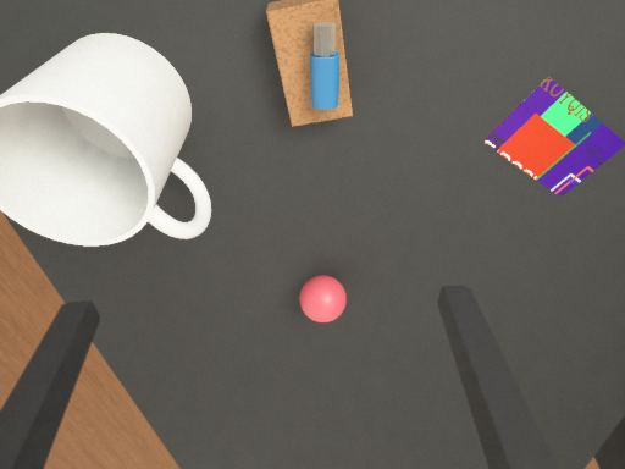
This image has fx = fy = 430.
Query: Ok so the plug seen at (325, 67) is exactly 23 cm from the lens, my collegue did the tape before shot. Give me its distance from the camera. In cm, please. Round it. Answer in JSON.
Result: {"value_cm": 23}
